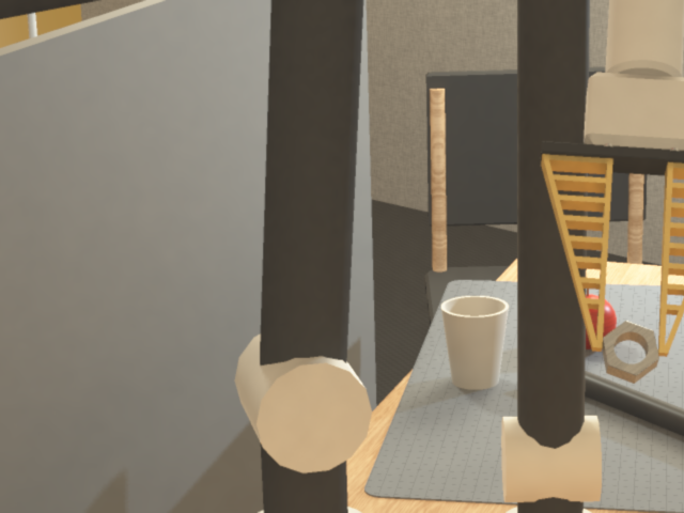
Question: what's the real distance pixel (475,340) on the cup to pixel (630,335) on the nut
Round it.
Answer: 92 centimeters.

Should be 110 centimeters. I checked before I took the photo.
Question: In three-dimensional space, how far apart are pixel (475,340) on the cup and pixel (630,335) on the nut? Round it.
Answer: 110 centimeters.

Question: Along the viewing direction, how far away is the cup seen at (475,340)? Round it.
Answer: 215 centimeters.

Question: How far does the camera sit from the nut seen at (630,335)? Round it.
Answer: 106 centimeters.

